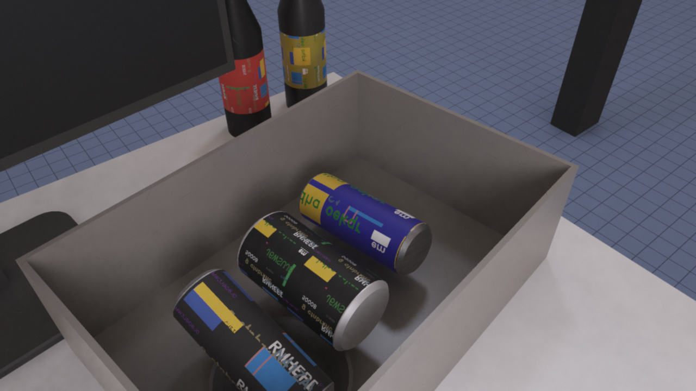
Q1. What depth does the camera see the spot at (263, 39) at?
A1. 2268 millimetres

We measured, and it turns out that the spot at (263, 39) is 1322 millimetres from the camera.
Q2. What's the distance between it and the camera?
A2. 1322 millimetres

